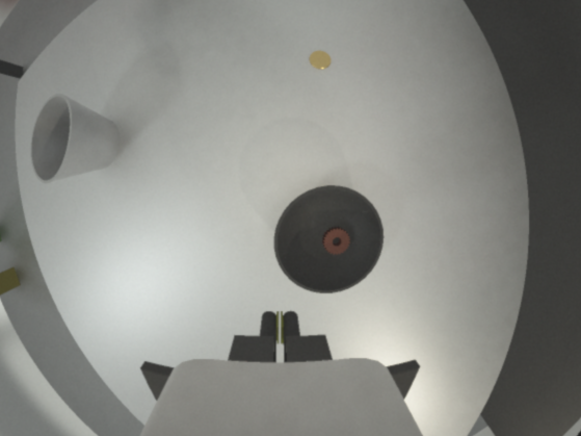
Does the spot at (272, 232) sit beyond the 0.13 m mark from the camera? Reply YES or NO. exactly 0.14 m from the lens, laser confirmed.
YES
